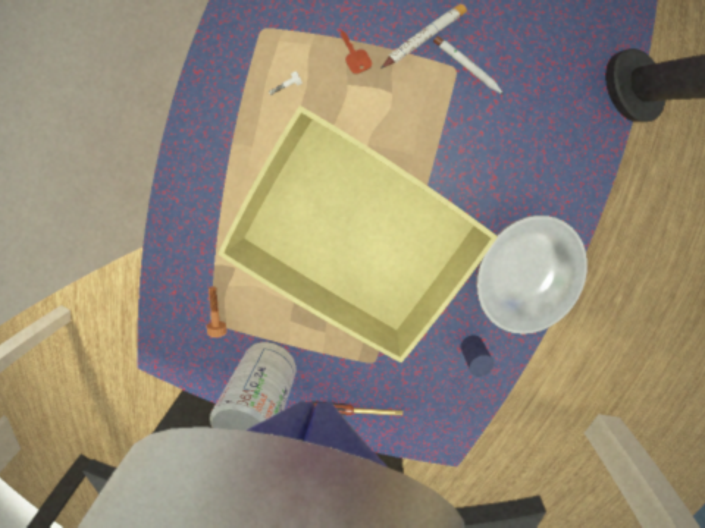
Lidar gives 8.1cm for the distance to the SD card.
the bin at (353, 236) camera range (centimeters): 35.4
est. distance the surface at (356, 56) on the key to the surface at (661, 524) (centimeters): 159.8
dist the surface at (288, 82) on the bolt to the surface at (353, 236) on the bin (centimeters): 16.8
